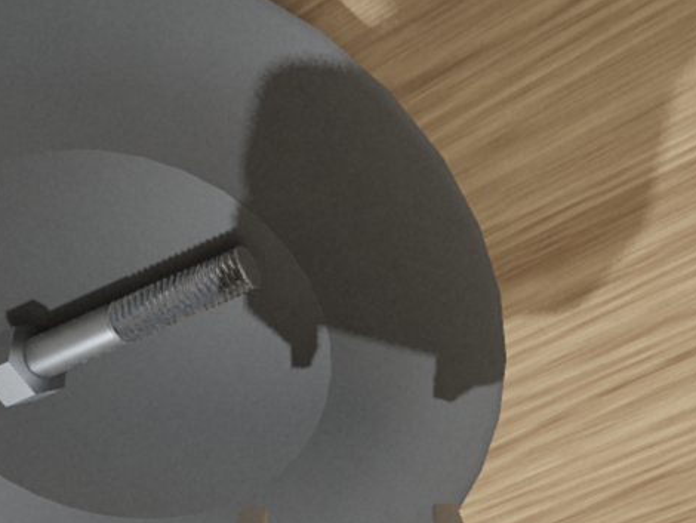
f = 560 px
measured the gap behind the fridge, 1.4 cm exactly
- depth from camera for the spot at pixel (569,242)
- 15.2 cm
